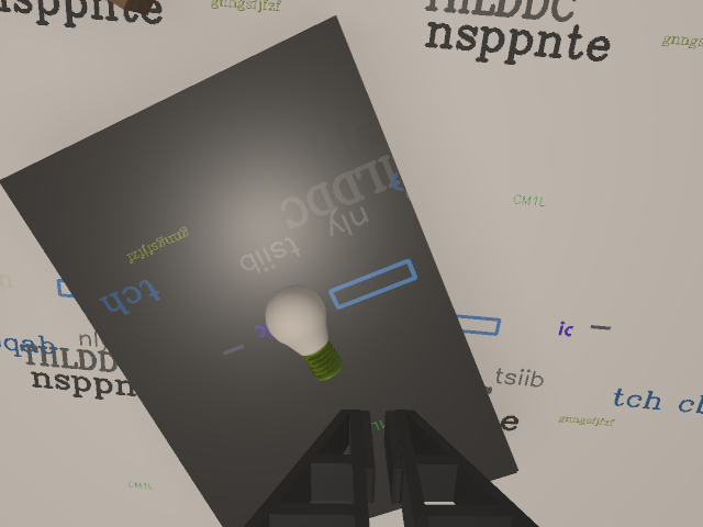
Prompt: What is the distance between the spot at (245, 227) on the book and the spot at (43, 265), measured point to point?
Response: 11.6 cm

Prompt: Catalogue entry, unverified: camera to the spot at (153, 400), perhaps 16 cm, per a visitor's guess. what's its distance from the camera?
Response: 25.7 cm

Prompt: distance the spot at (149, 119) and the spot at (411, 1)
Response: 11.7 cm

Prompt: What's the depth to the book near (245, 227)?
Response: 22.7 cm

